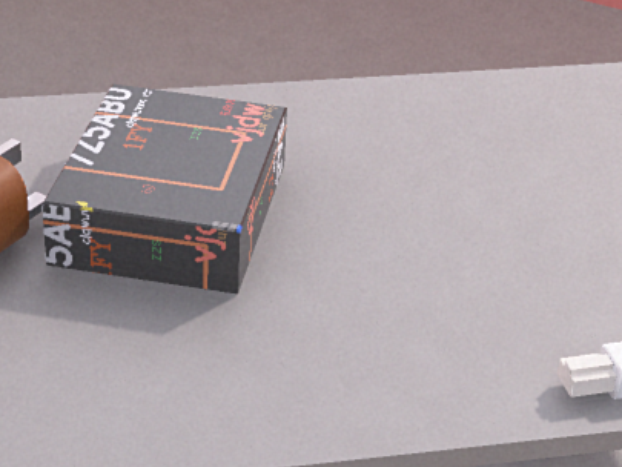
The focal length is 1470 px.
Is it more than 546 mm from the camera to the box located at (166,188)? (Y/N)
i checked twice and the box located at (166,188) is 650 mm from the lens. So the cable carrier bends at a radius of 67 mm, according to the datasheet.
Y
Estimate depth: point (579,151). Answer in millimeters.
762
